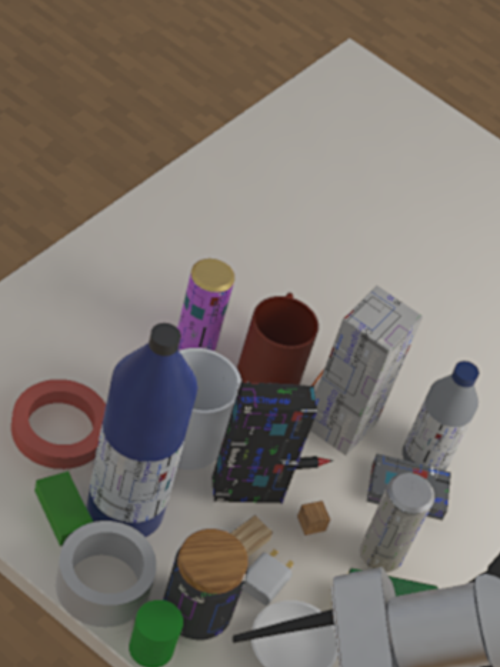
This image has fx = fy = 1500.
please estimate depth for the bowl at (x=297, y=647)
1.62 m
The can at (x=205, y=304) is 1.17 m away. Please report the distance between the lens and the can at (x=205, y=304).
1.17 m
